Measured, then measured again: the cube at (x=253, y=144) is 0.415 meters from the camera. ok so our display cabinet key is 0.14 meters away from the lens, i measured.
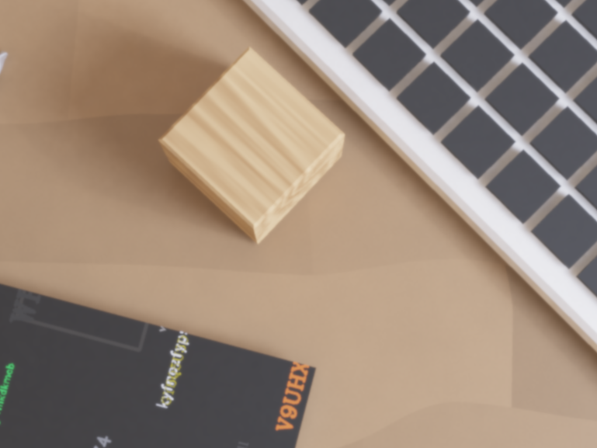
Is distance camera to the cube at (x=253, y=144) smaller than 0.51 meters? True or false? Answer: True
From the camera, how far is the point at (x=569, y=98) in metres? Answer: Approximately 0.442 meters
